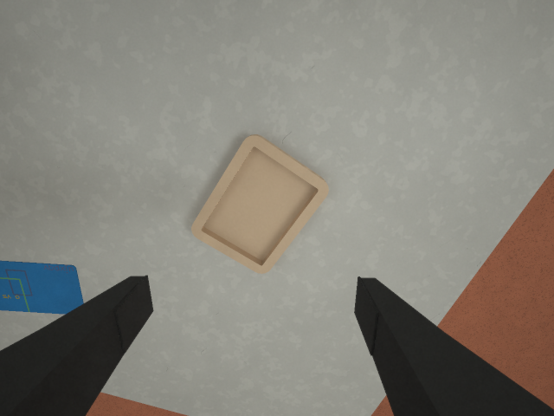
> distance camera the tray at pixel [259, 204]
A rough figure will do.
22cm or so.
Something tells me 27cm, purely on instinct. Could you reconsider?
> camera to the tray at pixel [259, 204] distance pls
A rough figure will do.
The camera is 22cm from the tray at pixel [259, 204].
